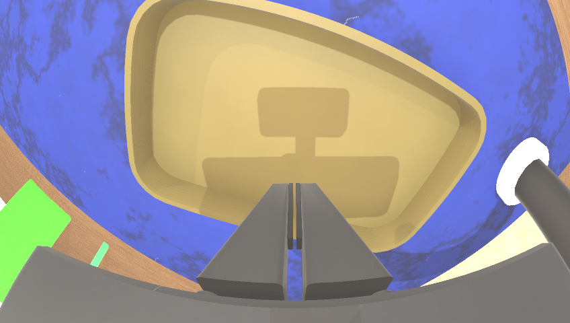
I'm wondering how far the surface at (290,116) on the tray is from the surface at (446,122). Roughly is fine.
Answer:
0.13m
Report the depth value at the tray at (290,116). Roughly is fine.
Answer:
0.16m
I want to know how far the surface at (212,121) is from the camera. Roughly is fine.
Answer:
0.17m
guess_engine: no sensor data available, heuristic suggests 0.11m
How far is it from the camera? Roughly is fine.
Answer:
0.17m
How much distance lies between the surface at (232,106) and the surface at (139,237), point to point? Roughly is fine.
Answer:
0.26m
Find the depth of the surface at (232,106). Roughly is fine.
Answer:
0.16m
